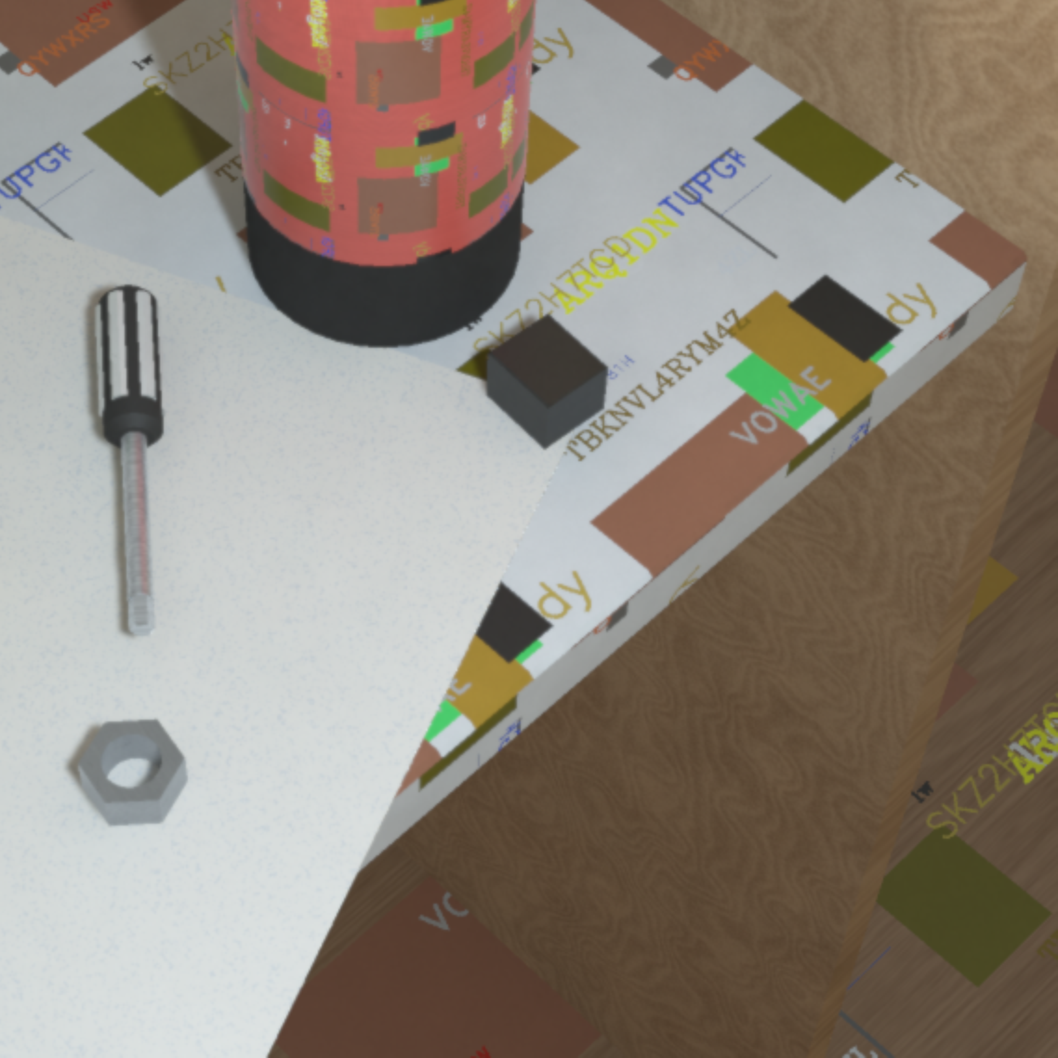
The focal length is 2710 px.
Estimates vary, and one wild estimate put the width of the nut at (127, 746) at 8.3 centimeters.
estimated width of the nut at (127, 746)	2.9 centimeters
